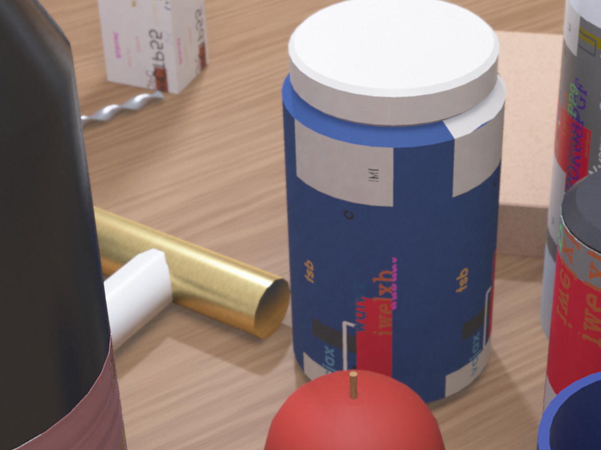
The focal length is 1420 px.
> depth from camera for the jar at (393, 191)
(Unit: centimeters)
49 cm
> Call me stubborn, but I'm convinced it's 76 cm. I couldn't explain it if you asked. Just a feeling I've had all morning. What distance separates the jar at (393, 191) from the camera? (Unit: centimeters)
49 cm
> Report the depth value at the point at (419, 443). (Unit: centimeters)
47 cm
